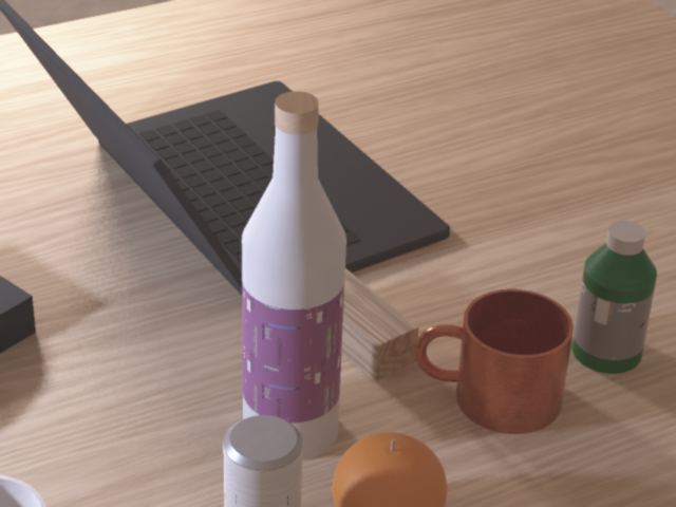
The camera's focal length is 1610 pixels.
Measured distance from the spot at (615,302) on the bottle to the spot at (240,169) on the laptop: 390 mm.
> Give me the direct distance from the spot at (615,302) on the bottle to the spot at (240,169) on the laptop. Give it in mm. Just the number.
390
